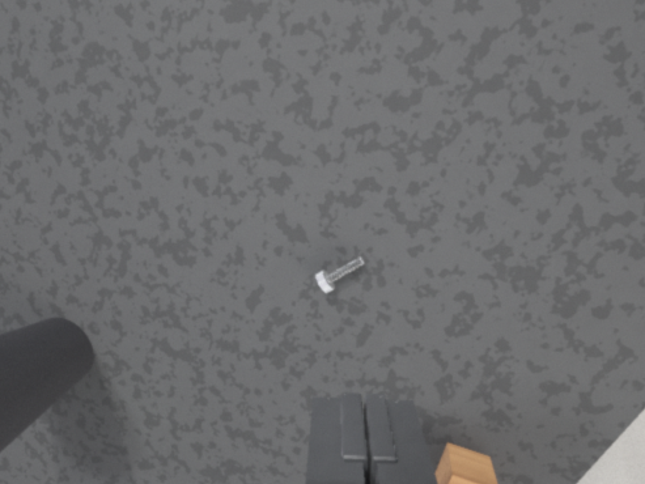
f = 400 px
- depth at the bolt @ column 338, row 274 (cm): 21.7
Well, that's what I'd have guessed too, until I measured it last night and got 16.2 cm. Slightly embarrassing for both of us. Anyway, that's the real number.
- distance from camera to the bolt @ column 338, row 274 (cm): 16.2
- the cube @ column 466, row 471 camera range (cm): 16.1
